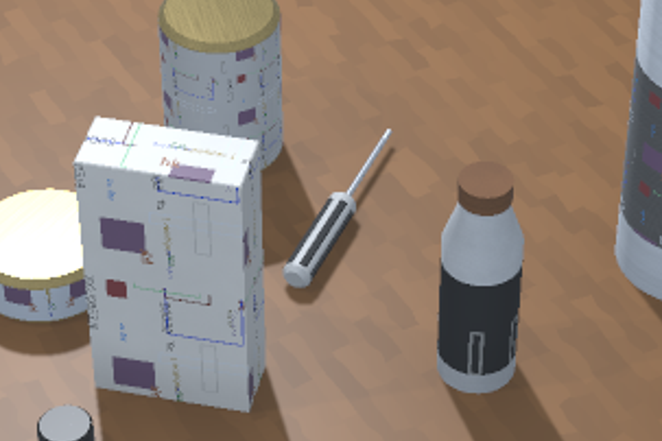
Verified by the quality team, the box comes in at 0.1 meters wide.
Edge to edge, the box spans 0.1 meters.
